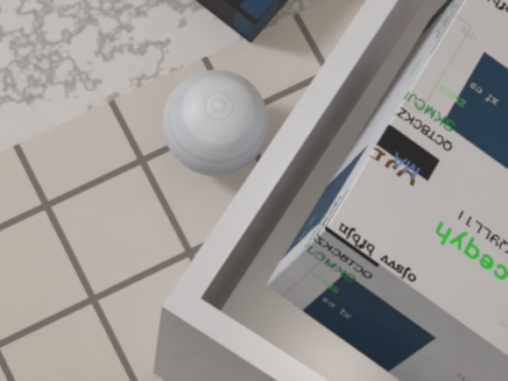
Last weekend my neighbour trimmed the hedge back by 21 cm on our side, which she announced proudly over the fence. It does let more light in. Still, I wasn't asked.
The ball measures 6 cm across.
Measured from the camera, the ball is 82 cm away.
